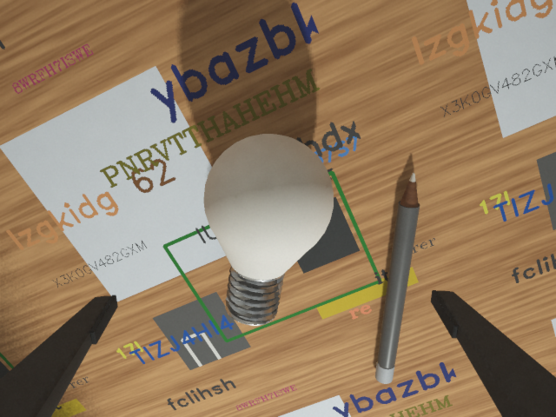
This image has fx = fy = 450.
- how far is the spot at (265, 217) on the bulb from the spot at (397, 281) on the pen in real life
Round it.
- 10 centimeters
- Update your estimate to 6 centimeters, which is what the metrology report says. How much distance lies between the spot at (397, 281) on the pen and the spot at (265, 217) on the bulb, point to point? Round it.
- 6 centimeters
